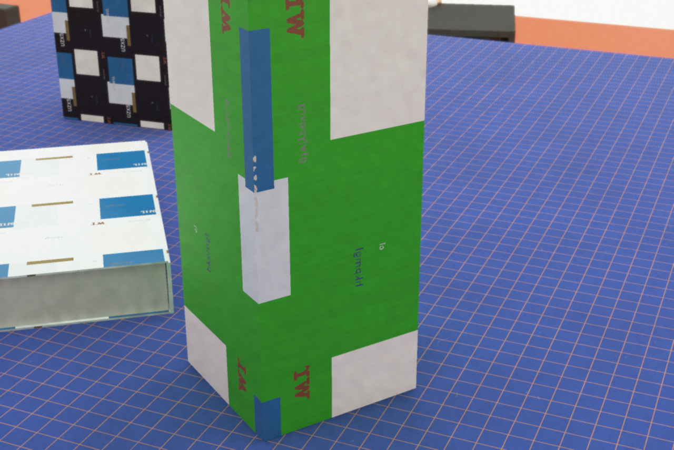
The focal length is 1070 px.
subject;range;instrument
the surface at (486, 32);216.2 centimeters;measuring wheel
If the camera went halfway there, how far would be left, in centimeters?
108.1 centimeters

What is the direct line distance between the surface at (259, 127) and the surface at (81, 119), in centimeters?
46.6 centimeters

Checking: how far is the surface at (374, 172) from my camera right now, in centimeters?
41.8 centimeters

